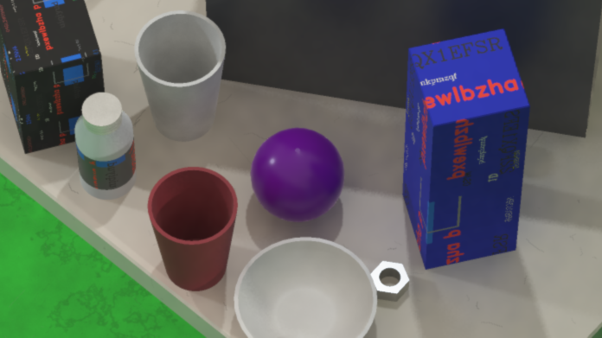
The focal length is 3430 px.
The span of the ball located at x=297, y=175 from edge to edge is 0.2 ft.
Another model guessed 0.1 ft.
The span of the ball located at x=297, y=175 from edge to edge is 0.2 ft.
